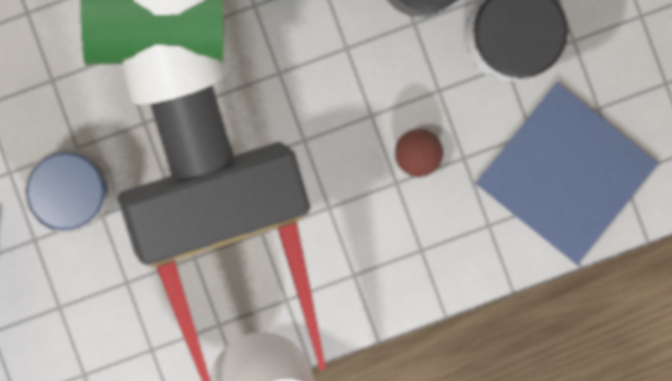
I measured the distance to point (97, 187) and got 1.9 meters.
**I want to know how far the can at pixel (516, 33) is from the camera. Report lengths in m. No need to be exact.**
1.9 meters.

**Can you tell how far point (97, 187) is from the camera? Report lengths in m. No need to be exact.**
That's 1.9 meters.

